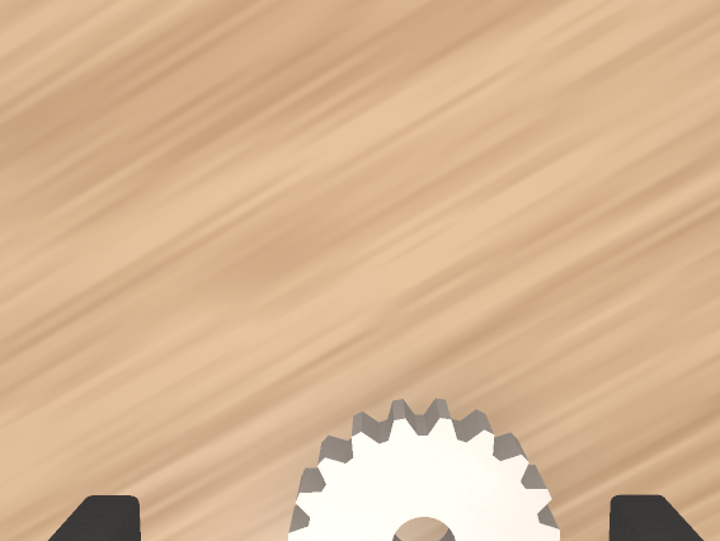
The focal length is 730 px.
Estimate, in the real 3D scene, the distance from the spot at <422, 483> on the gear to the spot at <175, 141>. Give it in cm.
8 cm
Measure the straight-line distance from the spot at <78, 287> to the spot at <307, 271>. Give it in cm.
5 cm
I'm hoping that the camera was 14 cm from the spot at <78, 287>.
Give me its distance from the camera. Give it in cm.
15 cm
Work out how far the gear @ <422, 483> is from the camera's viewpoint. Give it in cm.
14 cm
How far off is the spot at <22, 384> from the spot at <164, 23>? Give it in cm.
8 cm
